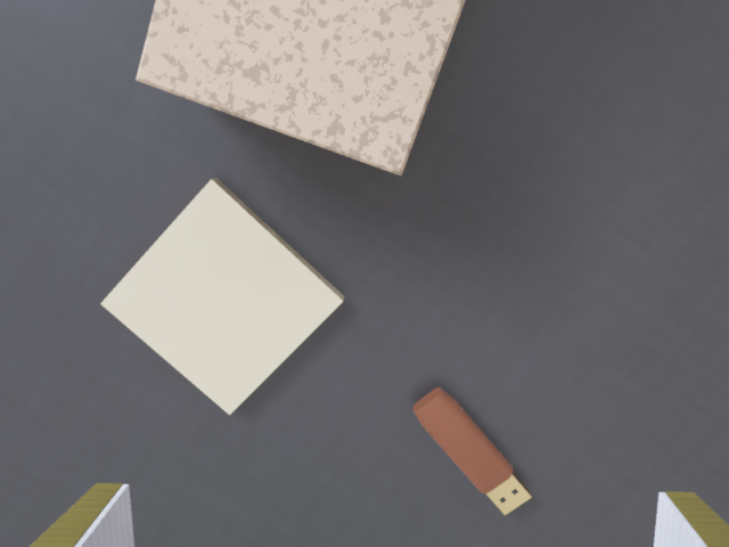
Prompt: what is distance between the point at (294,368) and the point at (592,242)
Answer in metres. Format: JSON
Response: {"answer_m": 0.11}

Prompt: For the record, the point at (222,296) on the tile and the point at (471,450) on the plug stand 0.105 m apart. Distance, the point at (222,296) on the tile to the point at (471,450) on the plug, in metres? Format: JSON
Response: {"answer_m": 0.105}

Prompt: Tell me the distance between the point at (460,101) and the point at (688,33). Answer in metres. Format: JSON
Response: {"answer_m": 0.075}

